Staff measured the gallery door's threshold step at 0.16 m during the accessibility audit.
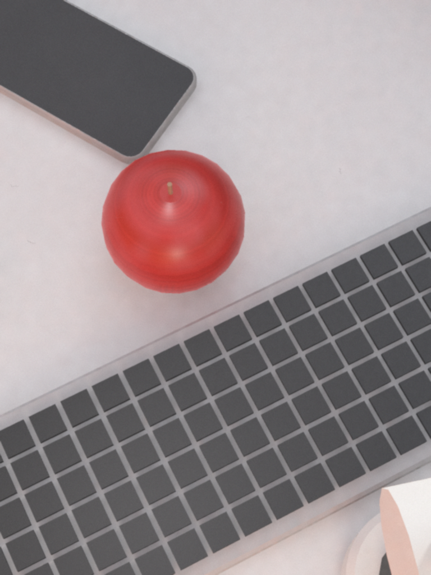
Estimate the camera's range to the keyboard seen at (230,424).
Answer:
0.582 m
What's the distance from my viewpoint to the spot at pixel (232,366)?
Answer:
0.596 m
